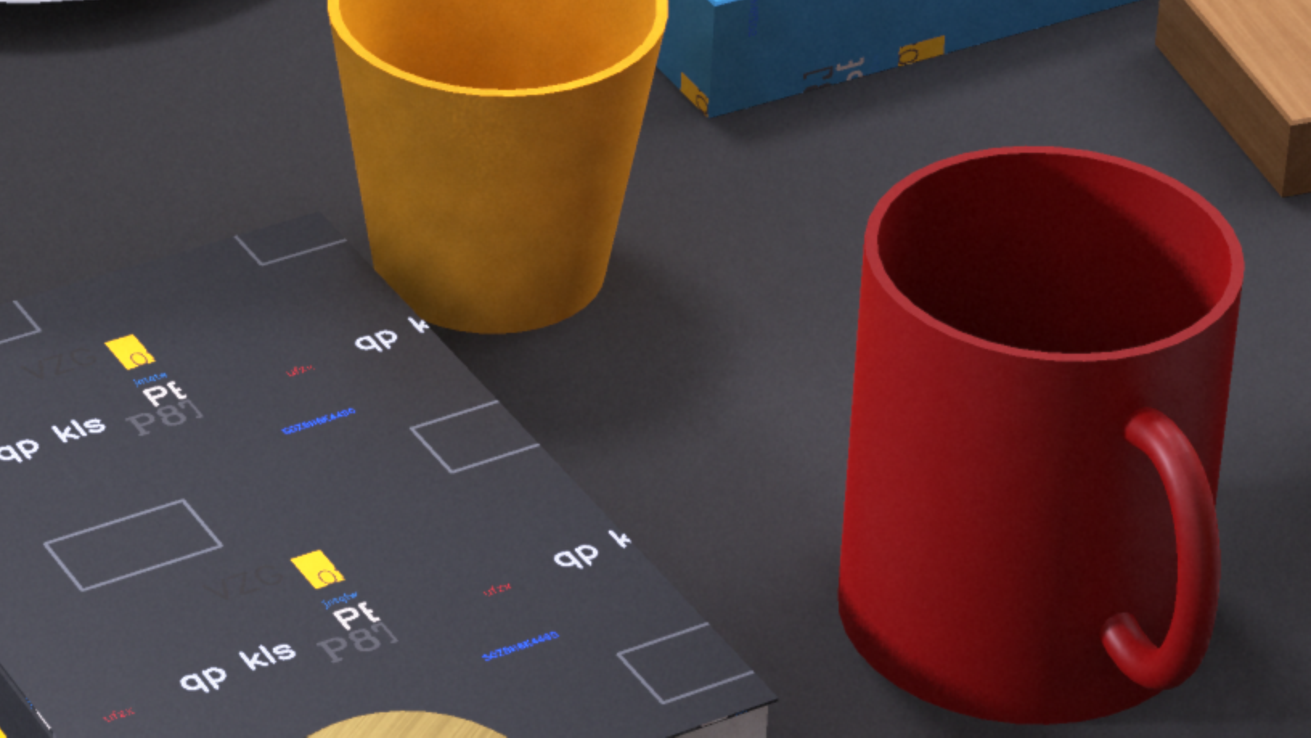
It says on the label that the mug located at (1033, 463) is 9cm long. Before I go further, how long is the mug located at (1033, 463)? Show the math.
Physical span = 9.0 cm (as stated)
Answer: 9.0 cm
